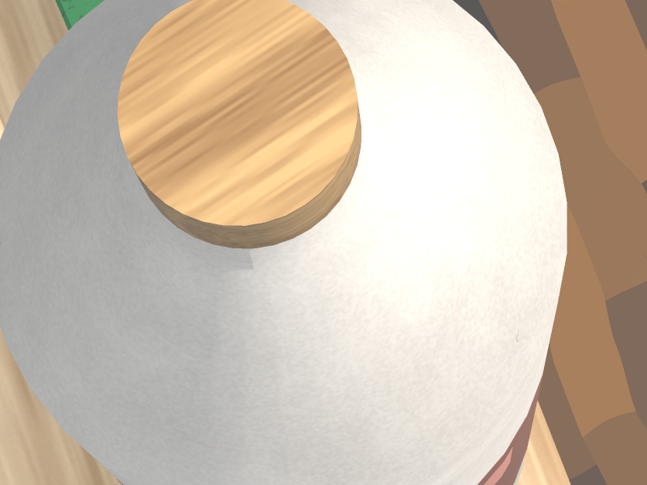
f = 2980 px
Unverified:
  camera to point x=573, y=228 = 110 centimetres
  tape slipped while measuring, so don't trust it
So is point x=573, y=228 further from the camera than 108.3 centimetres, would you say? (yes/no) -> Yes.
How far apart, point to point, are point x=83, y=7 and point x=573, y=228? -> Approx. 78 centimetres.
